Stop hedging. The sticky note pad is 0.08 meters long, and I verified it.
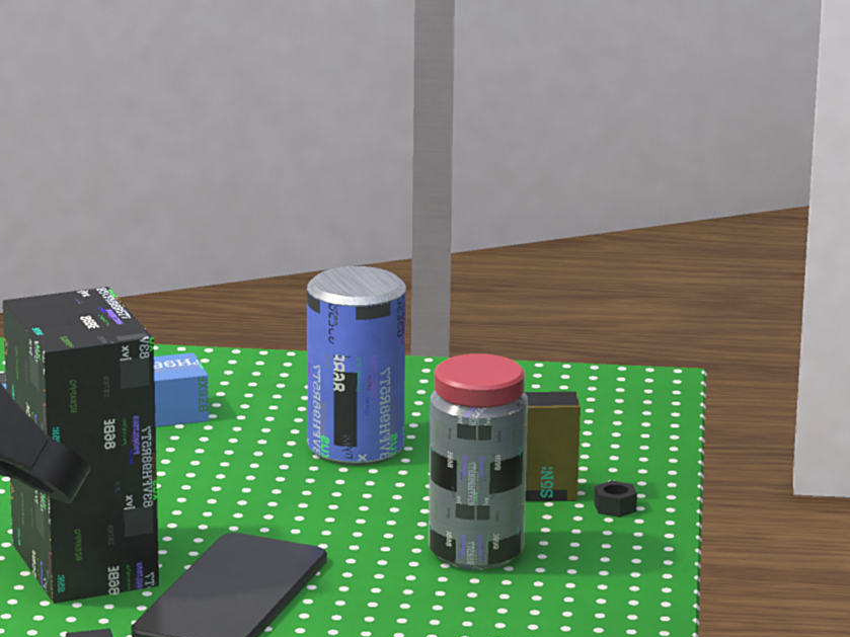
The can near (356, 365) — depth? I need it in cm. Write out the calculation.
True size ~ 13.4 cm
Endpoints: (356, 266), (356, 465)
Apparent size = 465 - 266 = 199 px
Focal length ~ 3400 px
Depth = focal length * true size / apparent size = 3400 * 13.4 / 199 = 228.9 cm
